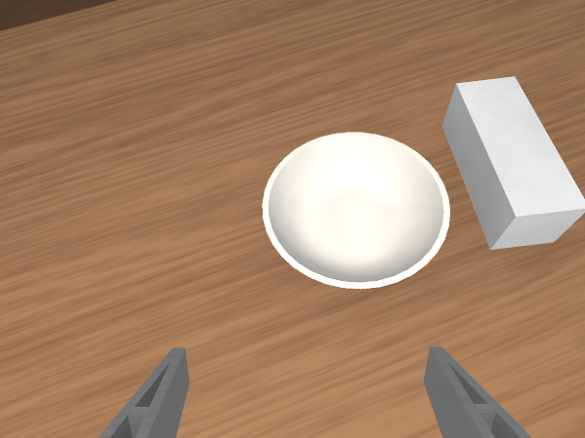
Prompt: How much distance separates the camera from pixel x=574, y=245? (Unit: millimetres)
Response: 200 mm

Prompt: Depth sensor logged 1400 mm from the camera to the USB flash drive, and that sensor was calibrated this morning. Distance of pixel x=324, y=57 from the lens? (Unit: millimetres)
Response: 290 mm

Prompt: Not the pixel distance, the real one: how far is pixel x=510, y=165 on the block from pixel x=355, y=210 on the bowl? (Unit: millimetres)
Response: 78 mm

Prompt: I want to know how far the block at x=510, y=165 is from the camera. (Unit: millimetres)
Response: 188 mm

